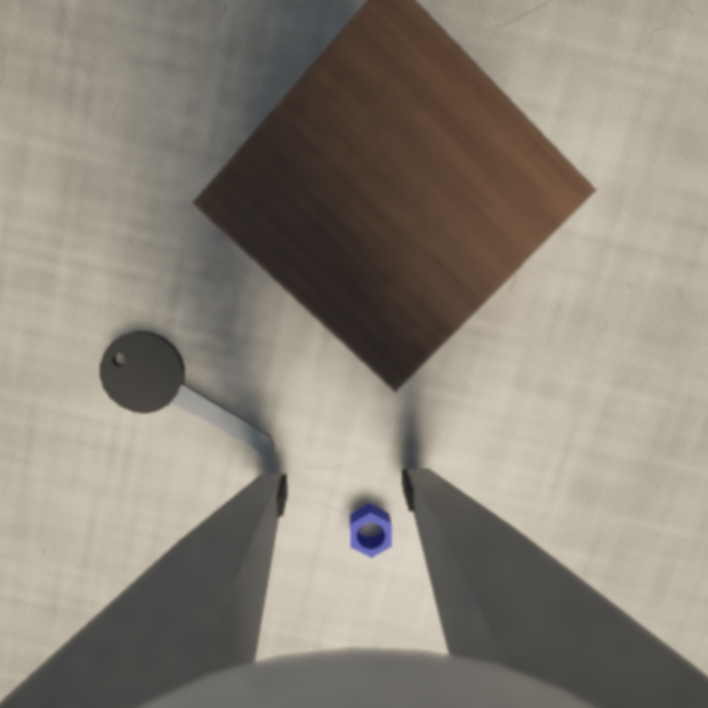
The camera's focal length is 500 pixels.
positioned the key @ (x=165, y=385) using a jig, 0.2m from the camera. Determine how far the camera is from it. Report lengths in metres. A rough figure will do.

0.2m

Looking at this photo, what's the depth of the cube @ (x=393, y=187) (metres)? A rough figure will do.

Approx. 0.12m

